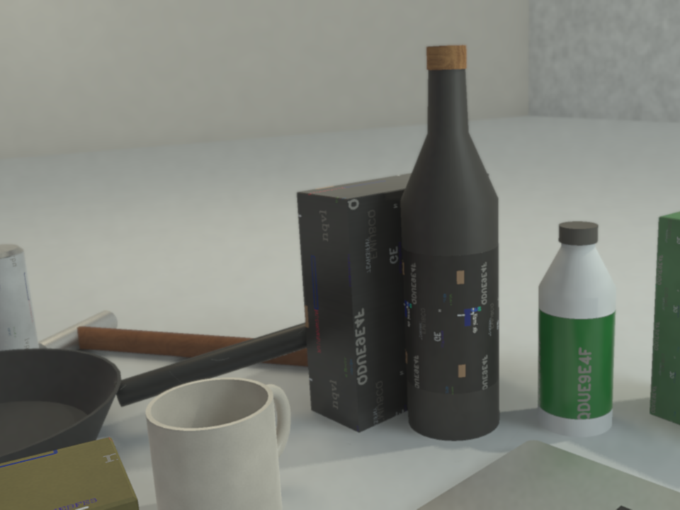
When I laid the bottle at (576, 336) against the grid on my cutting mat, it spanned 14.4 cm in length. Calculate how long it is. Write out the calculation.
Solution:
Physical span ≈ 14.4 cm (as stated)
Answer: 14.4 cm
